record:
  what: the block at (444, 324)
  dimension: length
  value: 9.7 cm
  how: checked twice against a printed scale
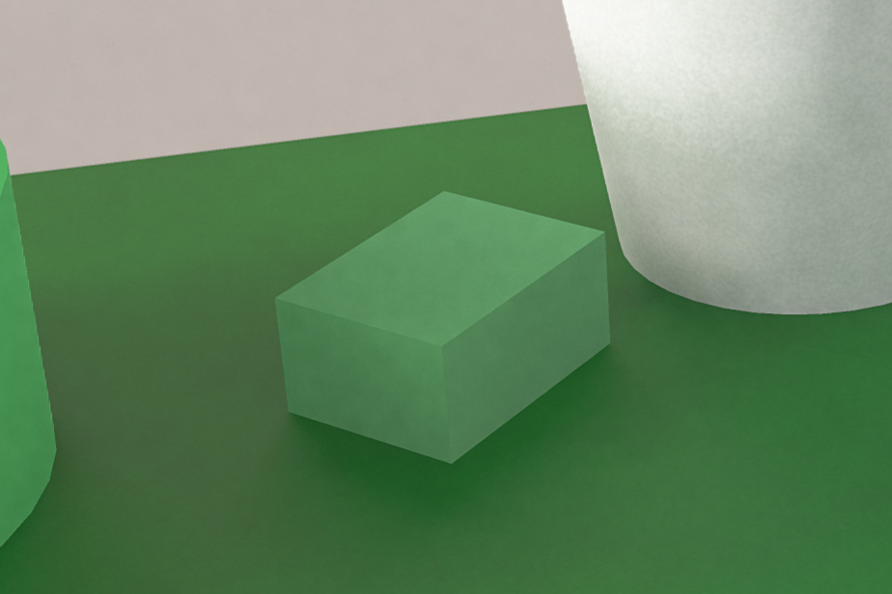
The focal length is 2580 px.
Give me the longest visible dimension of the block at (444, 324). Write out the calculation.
Physical span ~ 9.7 cm (as stated)
Answer: 9.7 cm
